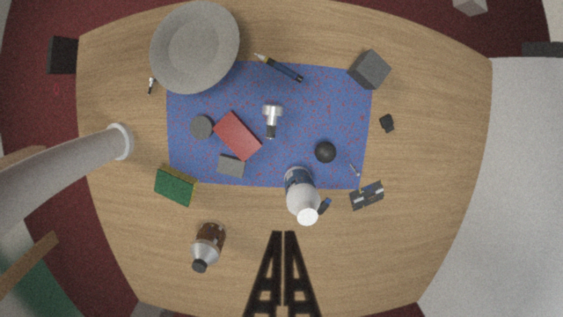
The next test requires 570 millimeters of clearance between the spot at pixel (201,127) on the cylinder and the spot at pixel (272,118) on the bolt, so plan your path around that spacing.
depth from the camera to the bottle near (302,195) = 311 millimeters
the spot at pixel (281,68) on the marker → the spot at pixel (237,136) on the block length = 147 millimeters
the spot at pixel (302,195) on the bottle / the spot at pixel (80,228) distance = 2484 millimeters
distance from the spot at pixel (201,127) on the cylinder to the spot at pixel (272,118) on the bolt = 134 millimeters
